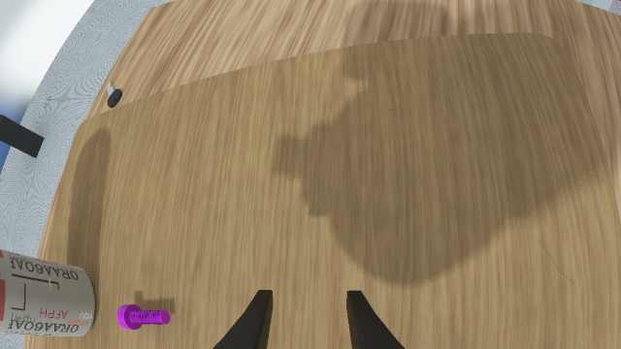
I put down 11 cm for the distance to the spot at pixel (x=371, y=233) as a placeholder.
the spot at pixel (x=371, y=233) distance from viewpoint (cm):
12.7
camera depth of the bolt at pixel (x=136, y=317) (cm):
13.6
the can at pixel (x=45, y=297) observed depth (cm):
12.4
